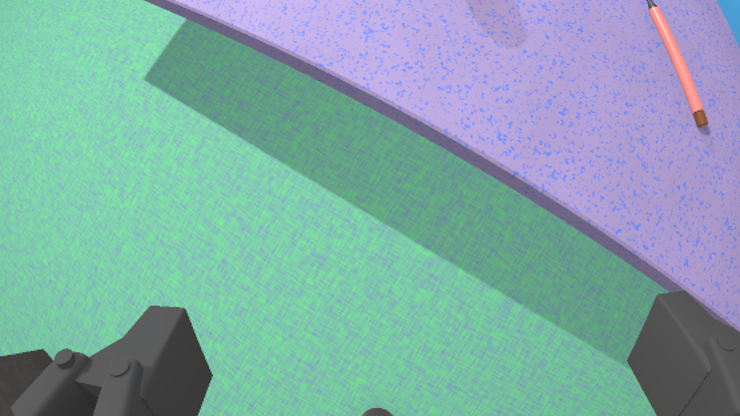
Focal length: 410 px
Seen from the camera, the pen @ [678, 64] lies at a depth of 233 mm.
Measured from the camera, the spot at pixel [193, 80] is 1083 mm away.
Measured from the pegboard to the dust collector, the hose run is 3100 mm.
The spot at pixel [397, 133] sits 1009 mm from the camera.
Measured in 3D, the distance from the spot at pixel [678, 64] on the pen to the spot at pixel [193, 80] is 1156 mm.
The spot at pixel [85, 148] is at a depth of 1091 mm.
